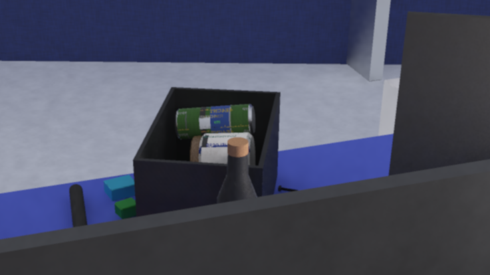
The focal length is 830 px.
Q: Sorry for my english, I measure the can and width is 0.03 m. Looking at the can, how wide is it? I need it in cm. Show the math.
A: Actual size = 3.0 cm (given)
So the width is 3.0 cm.
